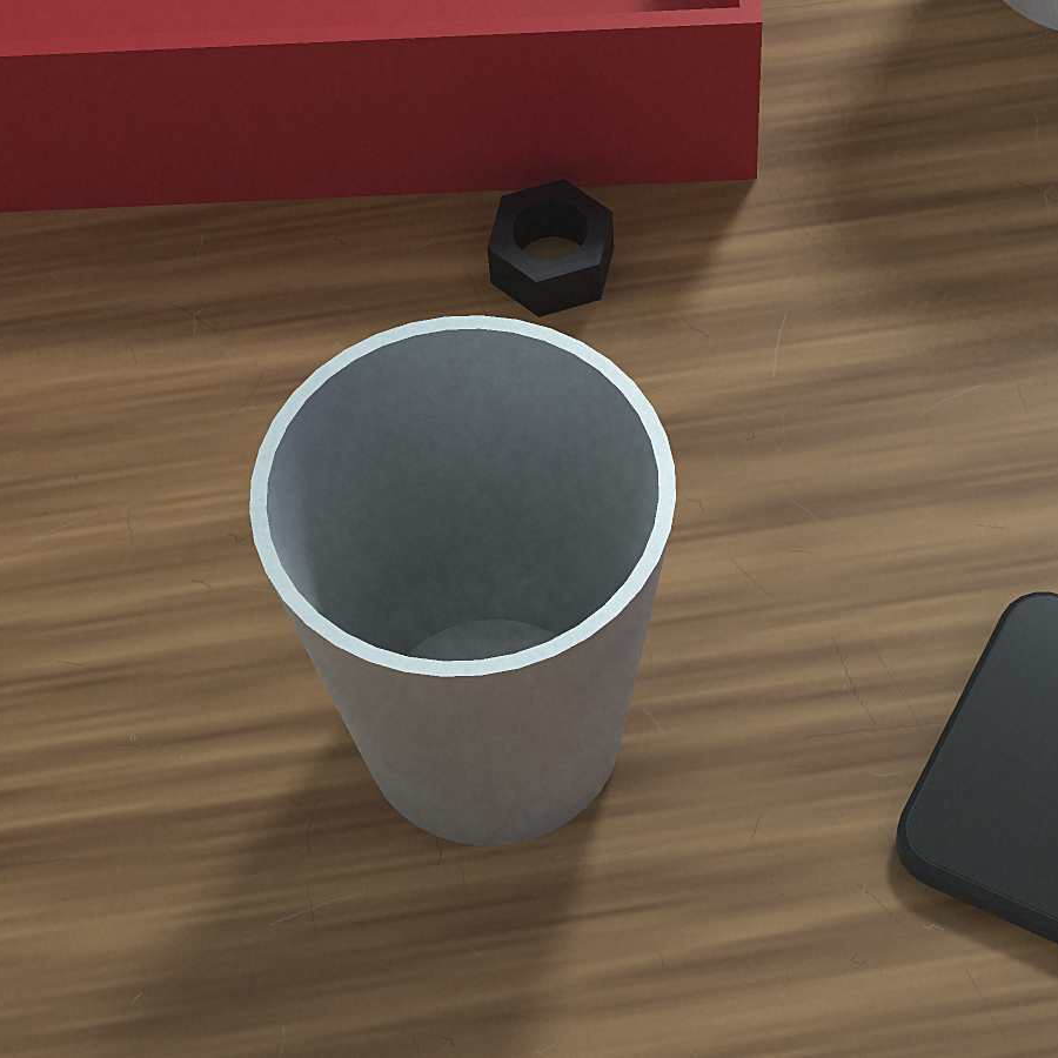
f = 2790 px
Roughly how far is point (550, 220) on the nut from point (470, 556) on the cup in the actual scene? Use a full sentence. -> As the crow flies, point (550, 220) on the nut to point (470, 556) on the cup is 0.104 meters.
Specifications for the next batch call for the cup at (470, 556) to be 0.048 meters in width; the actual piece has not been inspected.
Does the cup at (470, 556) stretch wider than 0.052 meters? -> Yes.
